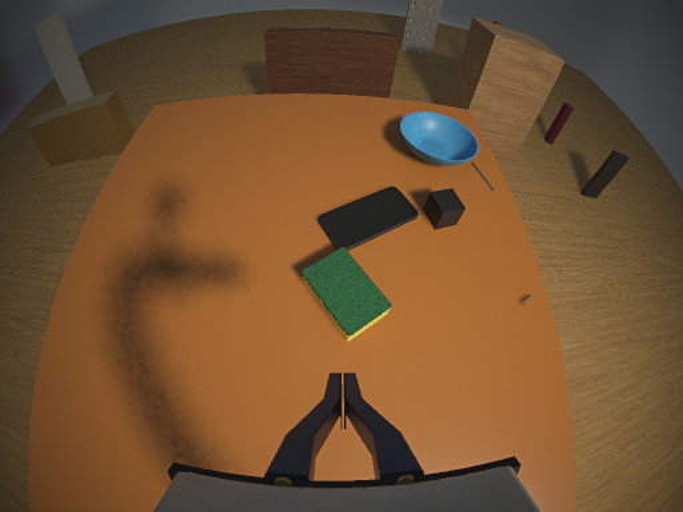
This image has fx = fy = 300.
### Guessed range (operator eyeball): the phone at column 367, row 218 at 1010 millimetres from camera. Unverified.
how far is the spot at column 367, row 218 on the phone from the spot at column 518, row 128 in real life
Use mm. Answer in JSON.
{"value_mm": 1740}

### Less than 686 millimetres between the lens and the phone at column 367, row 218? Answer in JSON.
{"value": true}

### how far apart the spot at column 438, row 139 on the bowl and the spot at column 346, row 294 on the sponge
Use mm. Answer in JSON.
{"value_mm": 416}

